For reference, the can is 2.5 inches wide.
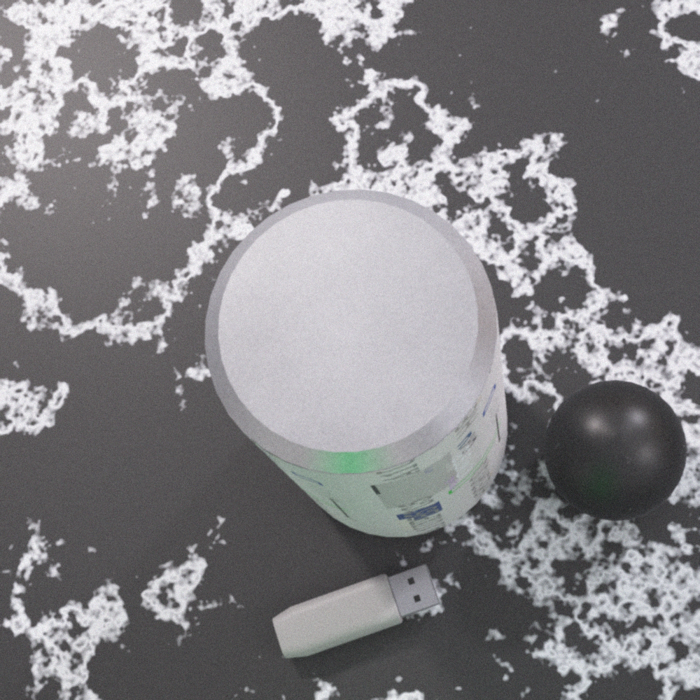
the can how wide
2.5 inches

